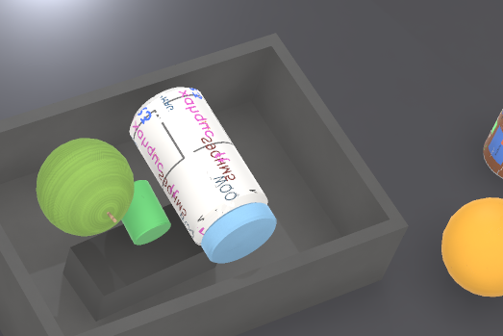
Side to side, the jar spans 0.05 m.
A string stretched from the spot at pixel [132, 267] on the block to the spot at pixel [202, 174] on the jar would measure 0.07 m.
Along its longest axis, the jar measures 0.11 m.
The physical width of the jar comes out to 0.05 m.
